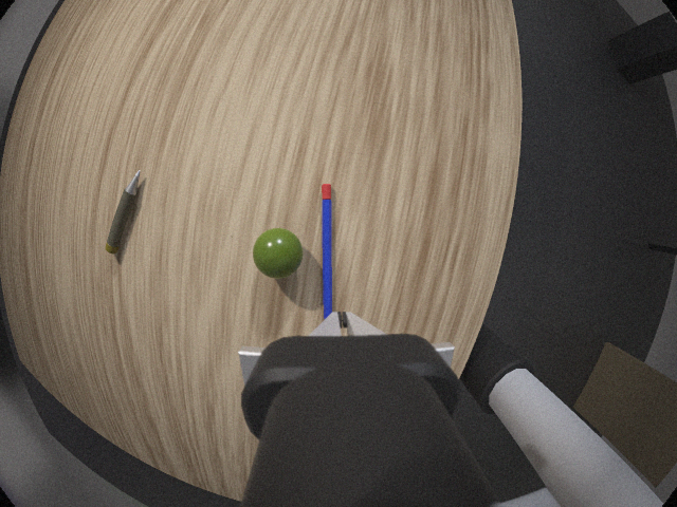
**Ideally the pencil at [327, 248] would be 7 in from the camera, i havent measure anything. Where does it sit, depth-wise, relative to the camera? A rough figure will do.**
The pencil at [327, 248] sits about 9 in away.

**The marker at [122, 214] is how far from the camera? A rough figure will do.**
About 8 in.

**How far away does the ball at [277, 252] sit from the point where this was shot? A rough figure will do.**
About 7 in.

